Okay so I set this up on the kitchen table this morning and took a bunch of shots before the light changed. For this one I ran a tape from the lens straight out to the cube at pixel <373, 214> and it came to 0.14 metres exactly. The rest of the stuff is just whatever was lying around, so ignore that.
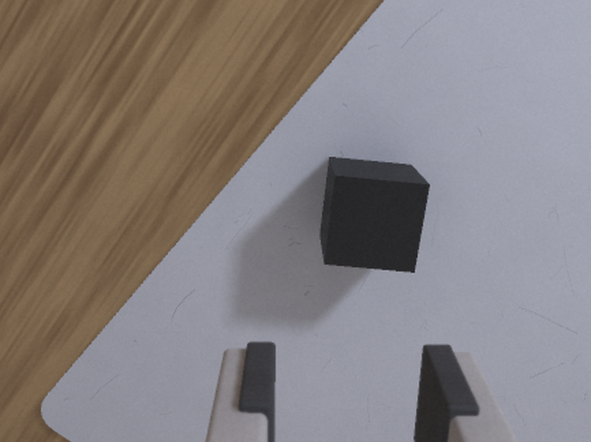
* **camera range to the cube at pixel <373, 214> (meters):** 0.14
